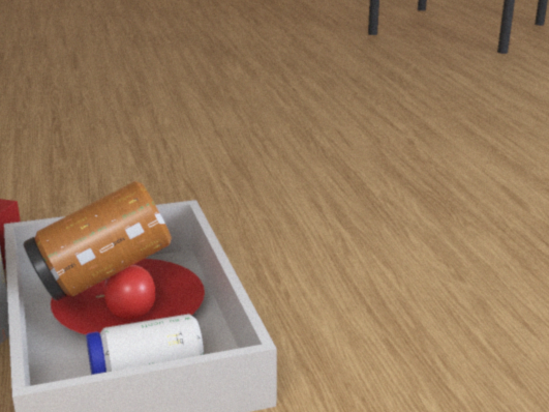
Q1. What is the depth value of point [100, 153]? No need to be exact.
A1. Around 1.53 m

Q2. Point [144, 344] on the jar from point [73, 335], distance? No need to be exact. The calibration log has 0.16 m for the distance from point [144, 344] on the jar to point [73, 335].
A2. 0.16 m

